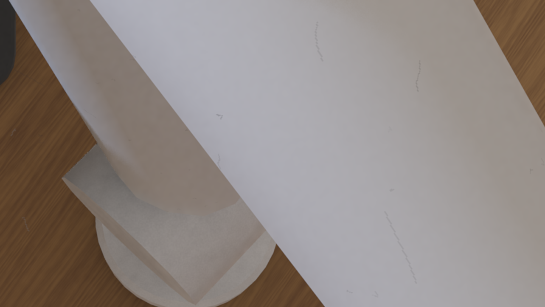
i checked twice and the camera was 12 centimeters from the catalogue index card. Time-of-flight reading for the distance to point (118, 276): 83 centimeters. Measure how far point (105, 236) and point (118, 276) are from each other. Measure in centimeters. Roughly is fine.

approximately 3 centimeters

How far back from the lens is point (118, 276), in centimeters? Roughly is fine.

83 centimeters

